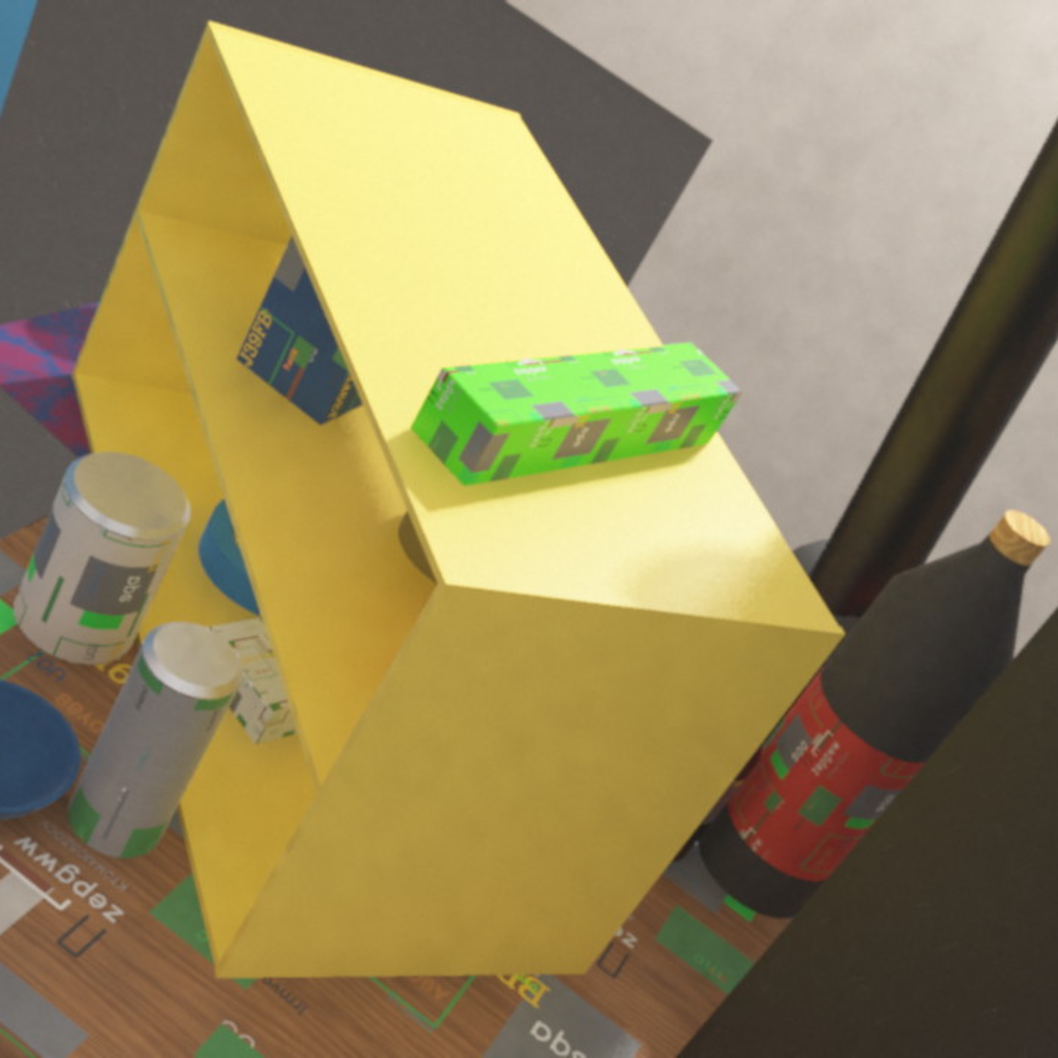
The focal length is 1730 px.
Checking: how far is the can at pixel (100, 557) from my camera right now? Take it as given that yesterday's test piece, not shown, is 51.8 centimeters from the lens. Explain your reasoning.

Real size ~ 12.5 cm
Edges: (62, 658), (142, 459)
Size in pixels = sqrt((142 - 62)**2 + (658 - 459)**2) = 214 px
Distance = focal length * real size / size in pixels = 1730 * 12.5 / 214 = 101.1 cm
